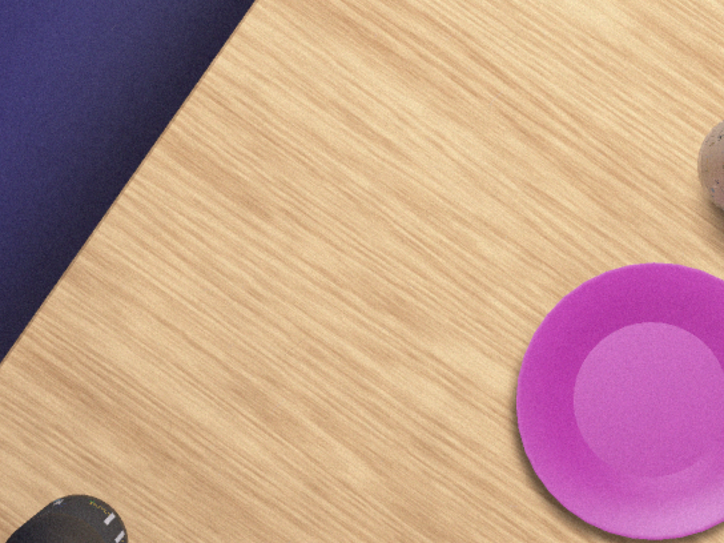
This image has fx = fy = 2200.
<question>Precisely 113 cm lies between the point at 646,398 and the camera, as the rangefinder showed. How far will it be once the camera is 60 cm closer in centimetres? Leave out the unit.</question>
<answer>53</answer>
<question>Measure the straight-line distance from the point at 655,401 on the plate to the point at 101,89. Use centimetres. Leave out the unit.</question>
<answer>67</answer>
